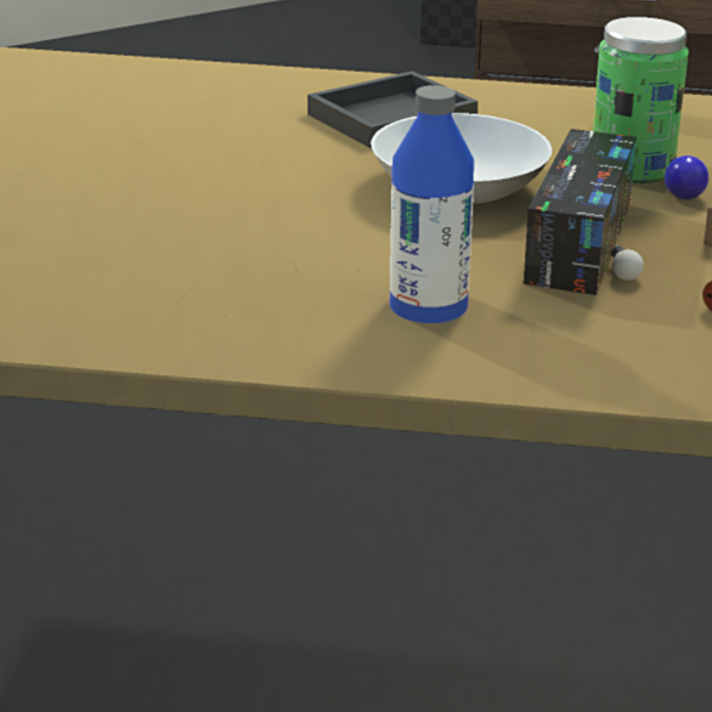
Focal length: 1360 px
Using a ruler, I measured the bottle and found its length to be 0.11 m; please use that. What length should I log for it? 0.11 m.
